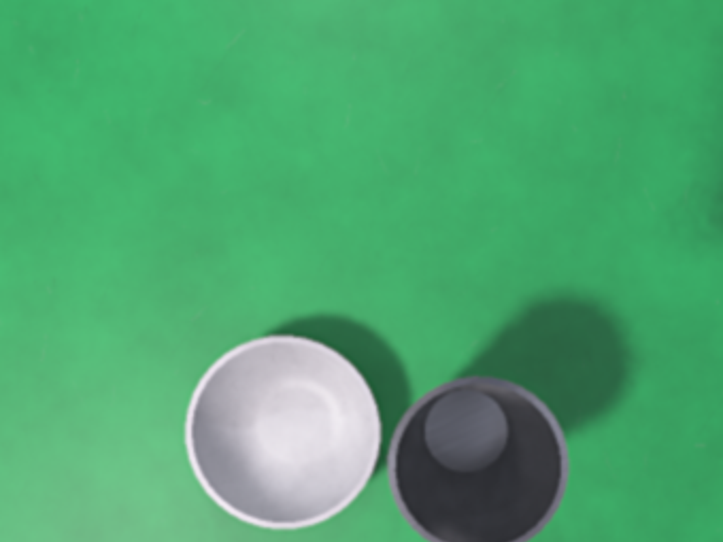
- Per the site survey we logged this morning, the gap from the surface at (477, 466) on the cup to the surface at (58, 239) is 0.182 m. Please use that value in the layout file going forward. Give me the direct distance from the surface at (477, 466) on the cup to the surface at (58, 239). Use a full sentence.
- A straight line from the surface at (477, 466) on the cup to the surface at (58, 239) would be 0.182 m long.
